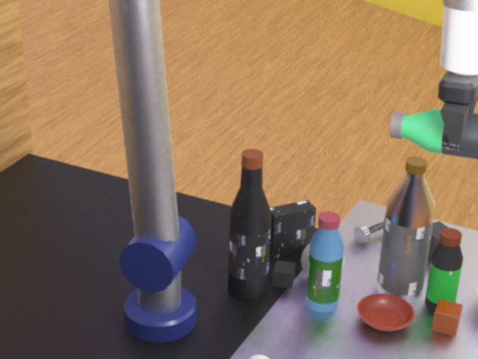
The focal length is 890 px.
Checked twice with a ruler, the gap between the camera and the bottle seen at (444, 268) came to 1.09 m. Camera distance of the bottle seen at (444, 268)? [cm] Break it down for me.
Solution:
Distance = 109.0 cm, as given
There's nothing to calculate: the depth is 109.0 cm.
